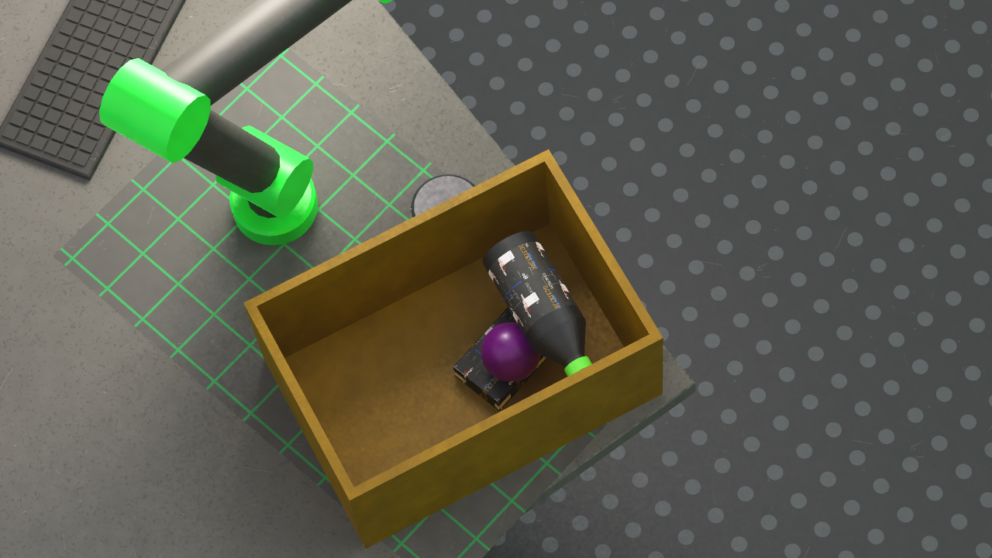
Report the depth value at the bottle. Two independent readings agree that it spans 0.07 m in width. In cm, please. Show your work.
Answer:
Actual size = 7.0 cm (as stated)
Edges: (515, 320), (567, 289)
Apparent size = sqrt((567 - 515)**2 + (320 - 289)**2) = 61 px
Focal length ~ 2620 px
Distance from the camera = focal length * actual size / apparent size = 2620 * 7.0 / 61 = 300.7 cm
